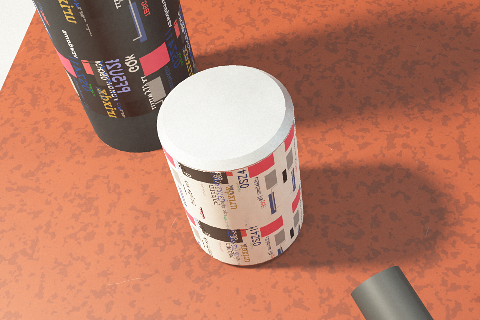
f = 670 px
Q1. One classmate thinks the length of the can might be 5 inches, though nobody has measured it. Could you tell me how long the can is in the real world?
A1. Estimated 4.9 inches.

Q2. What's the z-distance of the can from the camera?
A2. About 13.2 inches.

